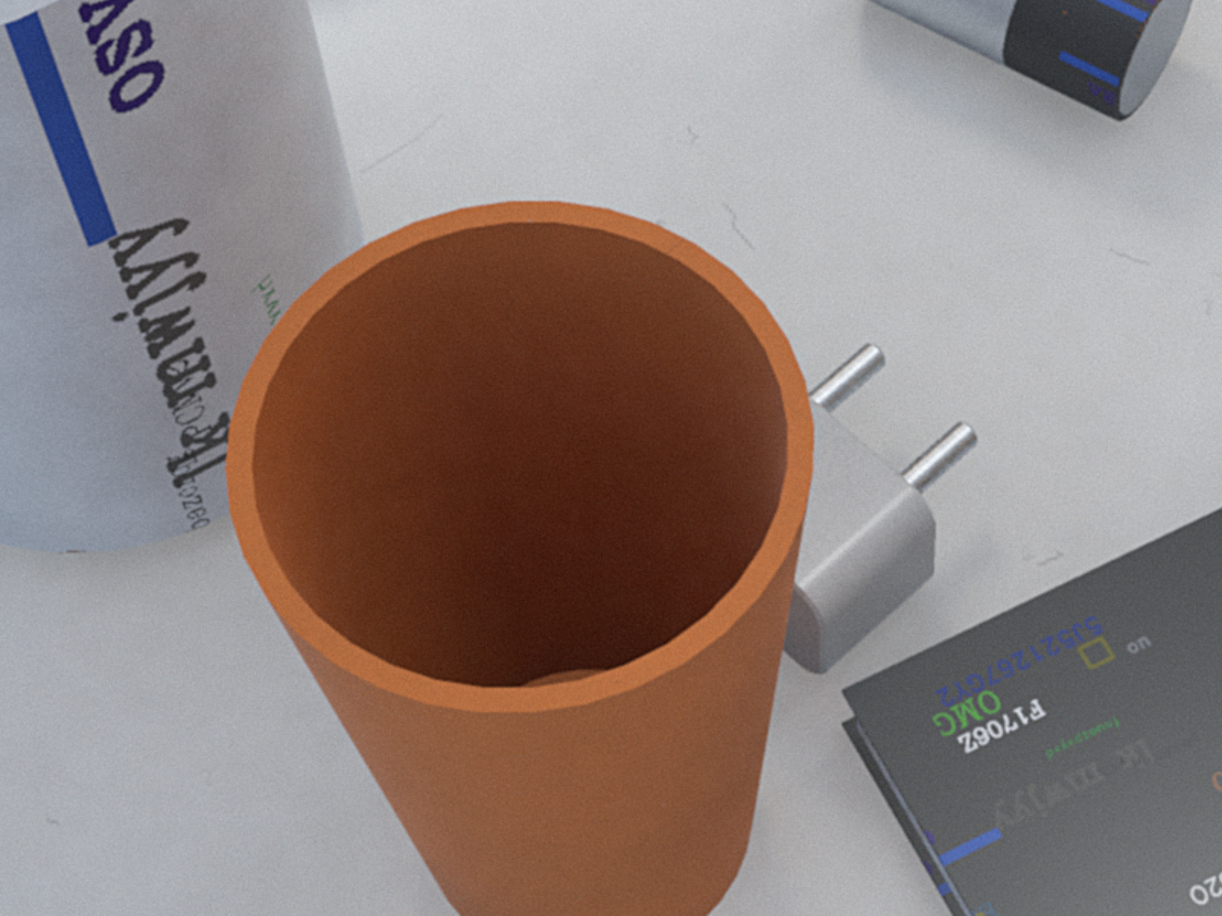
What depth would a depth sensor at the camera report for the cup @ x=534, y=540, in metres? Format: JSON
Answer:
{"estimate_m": 0.451}
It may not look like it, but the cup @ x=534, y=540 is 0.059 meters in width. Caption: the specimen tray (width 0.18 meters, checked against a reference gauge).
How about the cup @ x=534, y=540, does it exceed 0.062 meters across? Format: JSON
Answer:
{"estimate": false}
